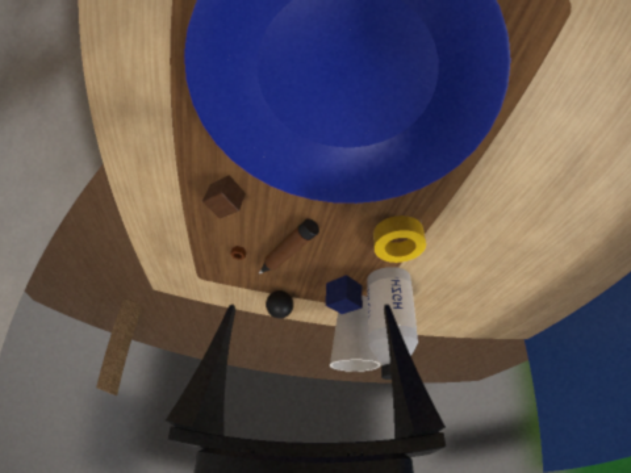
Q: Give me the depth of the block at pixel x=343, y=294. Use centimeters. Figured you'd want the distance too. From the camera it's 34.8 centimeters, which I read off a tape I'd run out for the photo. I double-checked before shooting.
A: 34.8
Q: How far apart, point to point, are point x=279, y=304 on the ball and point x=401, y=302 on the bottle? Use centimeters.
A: 16
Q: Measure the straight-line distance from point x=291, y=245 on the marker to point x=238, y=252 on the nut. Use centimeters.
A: 7.3
